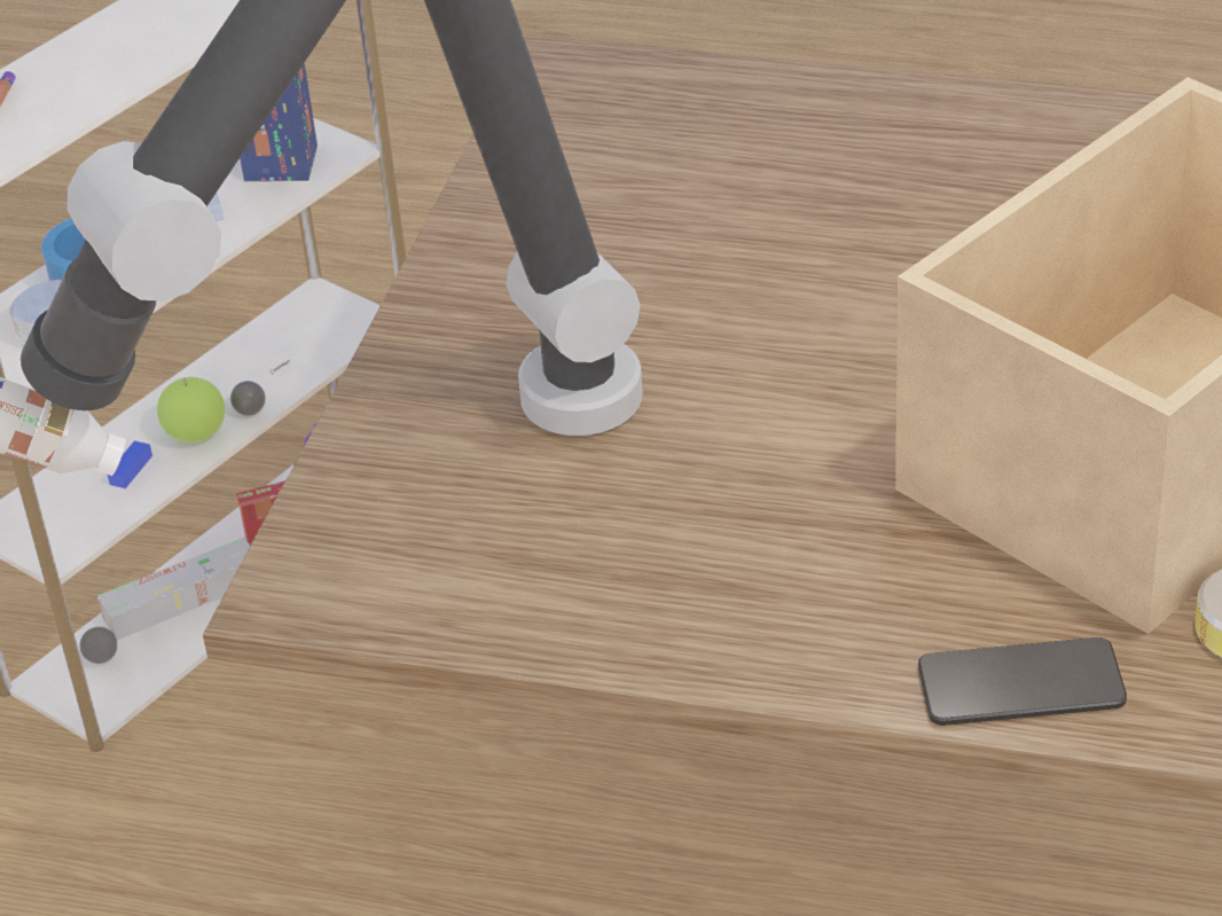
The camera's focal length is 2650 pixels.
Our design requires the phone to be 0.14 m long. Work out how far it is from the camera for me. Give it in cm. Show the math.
Physical size ≈ 15.1 cm
Edge pixels: (923, 690), (1119, 671)
Size in pixels = √((1119 − 923)² + (690 − 671)²) = 197 px
Distance from the camera = focal length × physical size / size in pixels = 2650 × 15.1 / 197 = 203.1 cm
